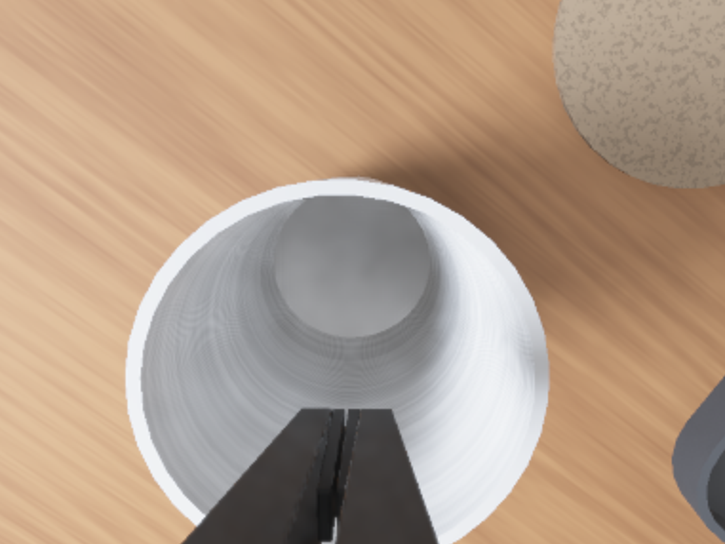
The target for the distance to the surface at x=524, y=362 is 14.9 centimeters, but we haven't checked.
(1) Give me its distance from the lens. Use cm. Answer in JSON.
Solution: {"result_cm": 15}
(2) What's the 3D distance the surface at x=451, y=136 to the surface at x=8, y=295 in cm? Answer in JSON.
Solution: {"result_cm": 16.8}
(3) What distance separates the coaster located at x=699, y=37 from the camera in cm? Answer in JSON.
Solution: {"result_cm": 22.2}
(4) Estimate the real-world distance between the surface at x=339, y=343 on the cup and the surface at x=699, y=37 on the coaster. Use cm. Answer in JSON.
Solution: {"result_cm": 16.4}
